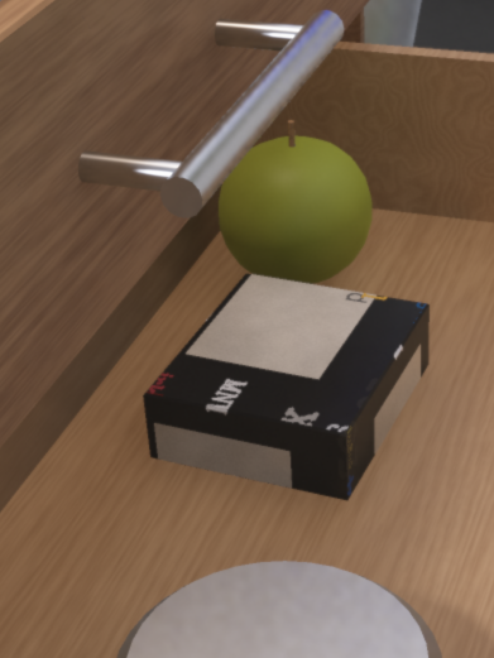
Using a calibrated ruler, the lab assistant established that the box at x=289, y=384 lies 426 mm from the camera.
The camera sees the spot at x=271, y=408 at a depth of 416 mm.
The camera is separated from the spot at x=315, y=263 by 498 mm.
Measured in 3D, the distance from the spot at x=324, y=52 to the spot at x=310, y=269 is 137 mm.
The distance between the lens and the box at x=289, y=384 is 426 mm.
